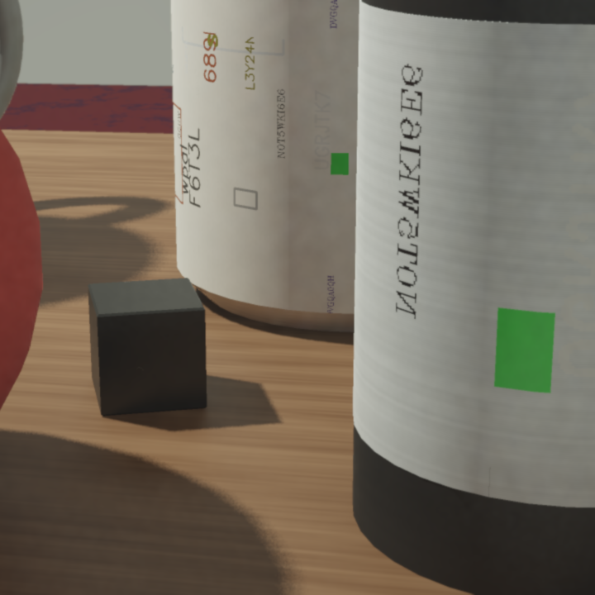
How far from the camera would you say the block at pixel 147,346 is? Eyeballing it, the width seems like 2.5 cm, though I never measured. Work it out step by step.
Real span ≈ 2.0 cm
Endpoints: (91, 350), (205, 343)
Span in pixels = √((205 − 91)² + (350 − 343)²) = 114 px
Focal length ≈ 1450 px
Distance = focal length × real span / span in pixels = 1450 × 2.0 / 114 = 25.4 cm
